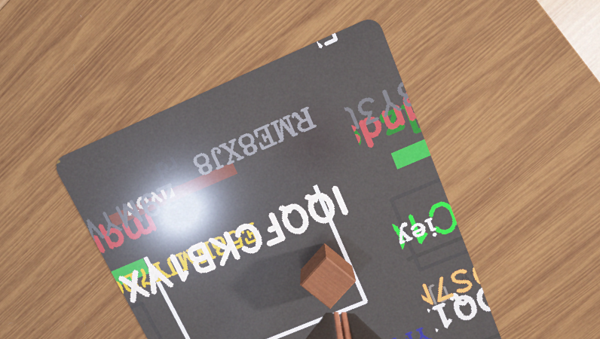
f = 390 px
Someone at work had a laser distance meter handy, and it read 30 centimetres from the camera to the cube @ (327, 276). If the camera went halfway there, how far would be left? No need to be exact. 15 centimetres
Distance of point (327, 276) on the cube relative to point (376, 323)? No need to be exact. 8 centimetres
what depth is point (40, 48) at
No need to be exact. 31 centimetres
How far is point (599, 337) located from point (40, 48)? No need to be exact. 52 centimetres
